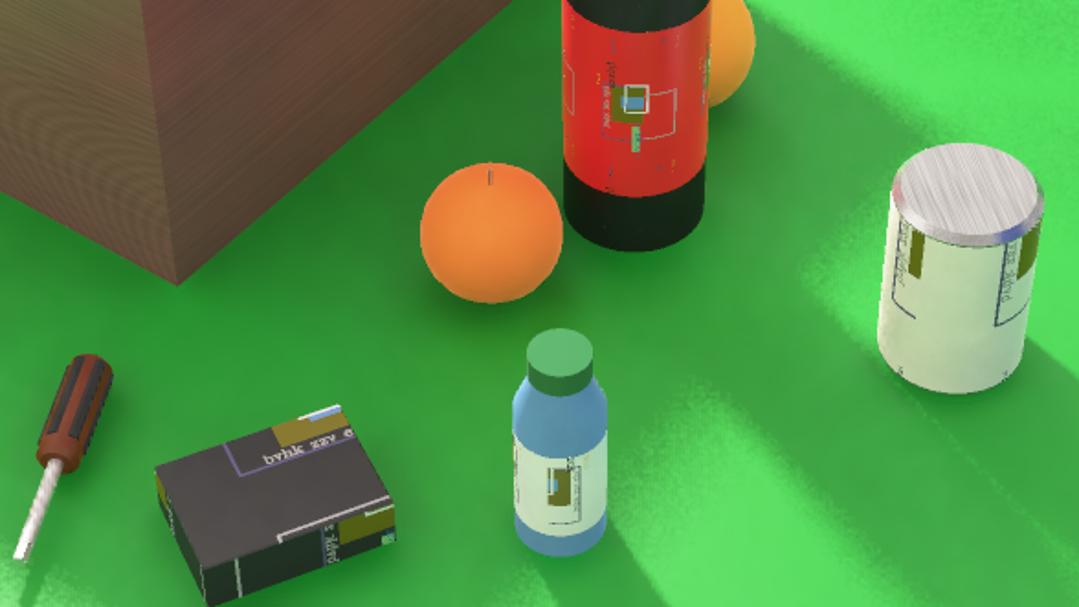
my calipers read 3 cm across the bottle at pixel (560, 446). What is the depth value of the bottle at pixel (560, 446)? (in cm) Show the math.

True size = 3.0 cm (your figure)
Edge pixels: (514, 442), (606, 442)
Size in pixels = 606 - 514 = 92 px
Focal length: about 2730 px
Depth = focal length * true size / size in pixels = 2730 * 3.0 / 92 = 89.0 cm
